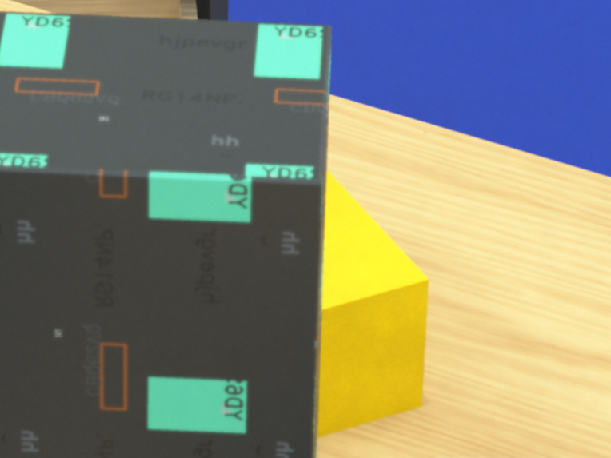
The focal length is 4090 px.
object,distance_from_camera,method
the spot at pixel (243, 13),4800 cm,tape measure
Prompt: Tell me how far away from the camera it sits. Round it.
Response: That 4800 cm doesn't fit this picture. I'd estimate 273 cm.

